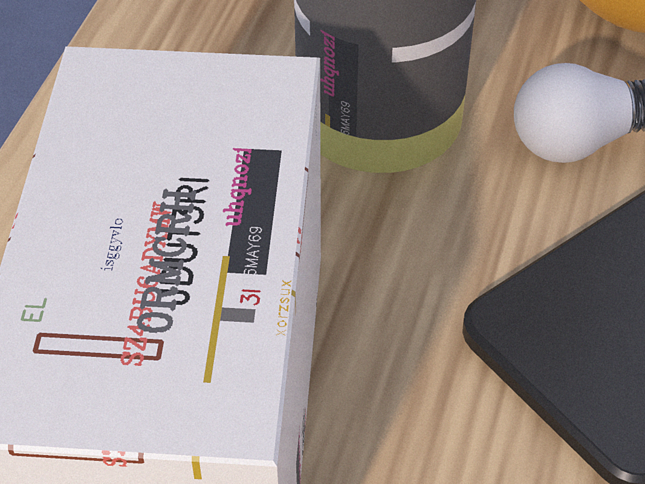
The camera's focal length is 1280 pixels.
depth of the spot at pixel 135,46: 17.8 in
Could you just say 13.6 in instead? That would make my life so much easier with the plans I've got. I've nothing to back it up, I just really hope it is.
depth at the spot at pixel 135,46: 17.8 in
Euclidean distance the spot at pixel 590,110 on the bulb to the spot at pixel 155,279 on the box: 6.7 in
